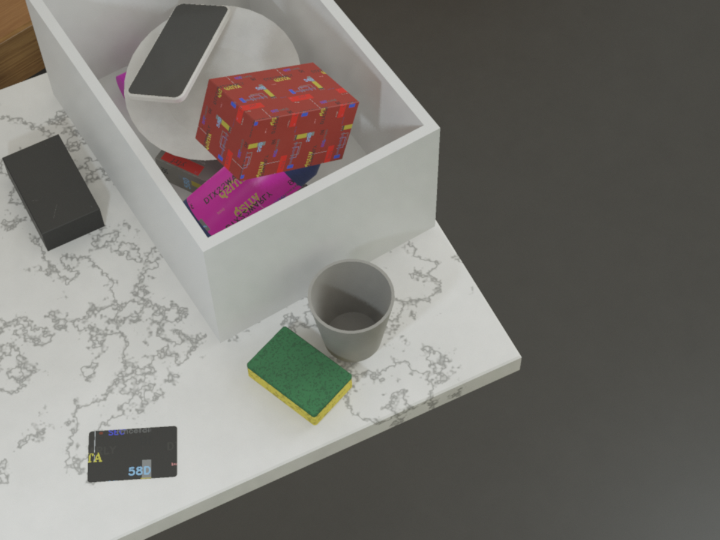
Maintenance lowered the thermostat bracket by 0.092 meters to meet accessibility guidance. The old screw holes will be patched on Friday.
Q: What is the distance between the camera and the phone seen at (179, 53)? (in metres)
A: 1.57 meters
